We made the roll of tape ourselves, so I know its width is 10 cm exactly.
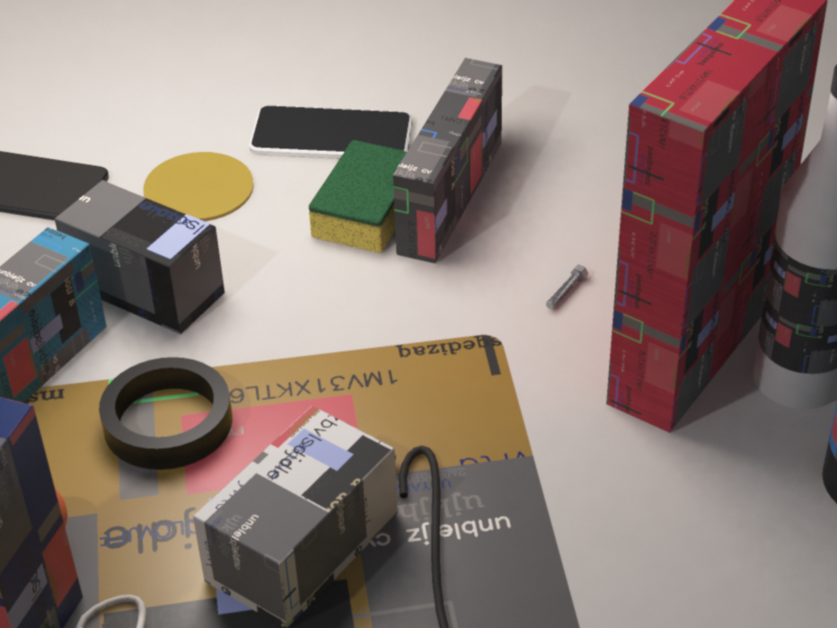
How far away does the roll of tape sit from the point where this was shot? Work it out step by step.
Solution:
Actual size = 10.0 cm (from the question)
Endpoints: (102, 424), (230, 402)
Size in pixels = √((230 - 102)² + (424 - 402)²) = 130 px
Focal length ≈ 1690 px
Depth = focal length · actual size / size in pixels = 1690 · 10.0 / 130 = 130.0 cm
